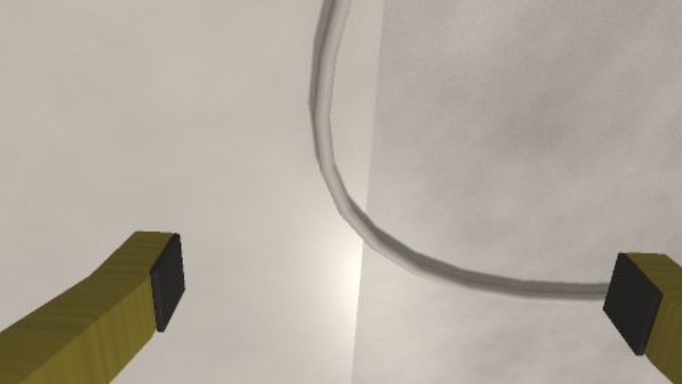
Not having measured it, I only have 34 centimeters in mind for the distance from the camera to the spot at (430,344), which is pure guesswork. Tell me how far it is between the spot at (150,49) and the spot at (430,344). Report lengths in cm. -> roughly 19.6 centimeters
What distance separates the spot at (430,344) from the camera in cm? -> roughly 27 centimeters
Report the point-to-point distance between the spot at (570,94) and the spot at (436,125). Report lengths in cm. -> roughly 5 centimeters
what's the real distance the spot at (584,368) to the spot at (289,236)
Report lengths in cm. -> roughly 20.8 centimeters
